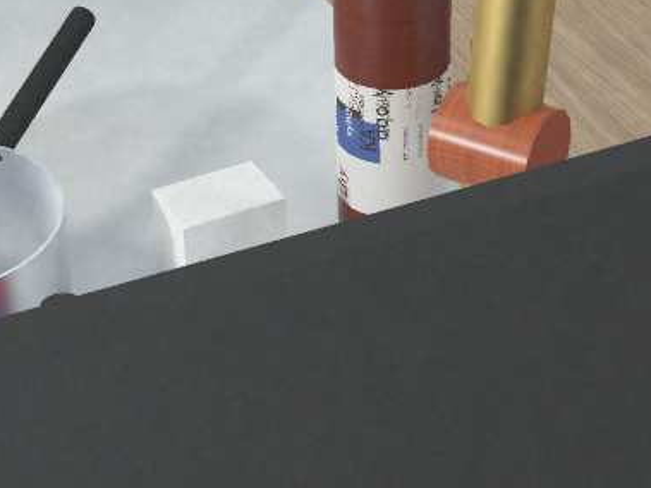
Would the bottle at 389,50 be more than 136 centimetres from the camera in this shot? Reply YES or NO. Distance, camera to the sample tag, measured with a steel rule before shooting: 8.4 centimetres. YES
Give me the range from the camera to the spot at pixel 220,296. Approx. 84.4 centimetres
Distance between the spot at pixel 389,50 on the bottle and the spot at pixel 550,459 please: Approx. 68.8 centimetres
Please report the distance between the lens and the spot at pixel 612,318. Approx. 94.1 centimetres
